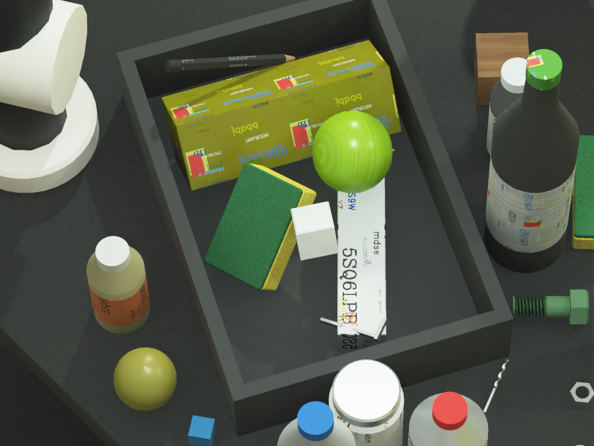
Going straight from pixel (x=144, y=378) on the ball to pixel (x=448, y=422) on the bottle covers 29 centimeters.
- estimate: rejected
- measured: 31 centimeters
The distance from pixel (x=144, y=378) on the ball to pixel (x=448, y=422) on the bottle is 31 centimeters.
